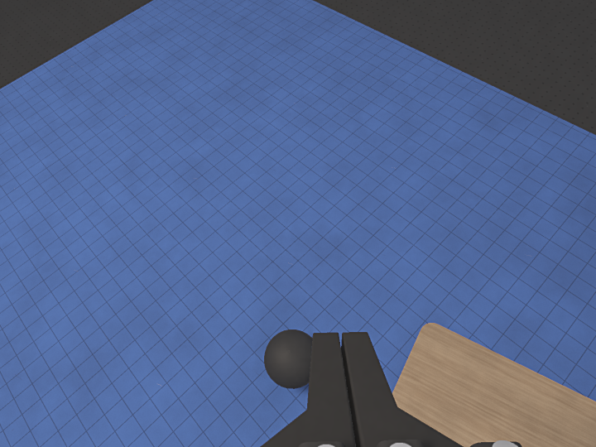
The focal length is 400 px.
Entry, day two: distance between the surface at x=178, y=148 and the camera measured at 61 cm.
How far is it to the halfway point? That would be 30.5 cm.
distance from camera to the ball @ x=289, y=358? 37.9 cm.
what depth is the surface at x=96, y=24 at That's 237.6 cm.
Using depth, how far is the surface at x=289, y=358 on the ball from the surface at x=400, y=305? It comes to 14.6 cm.
